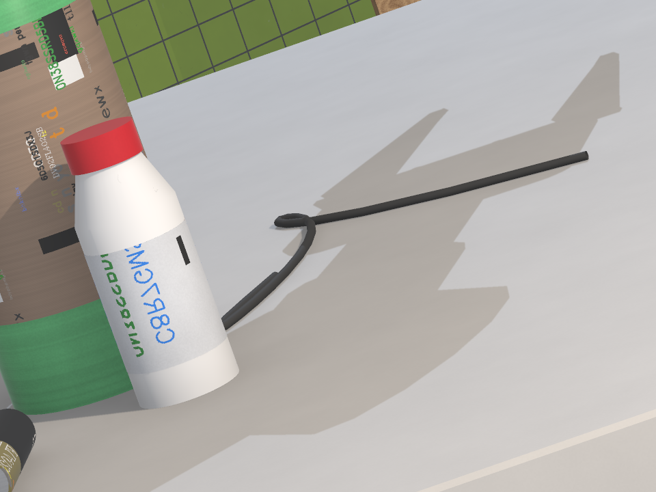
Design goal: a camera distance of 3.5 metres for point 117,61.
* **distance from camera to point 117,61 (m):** 4.5
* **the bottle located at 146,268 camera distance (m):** 1.4
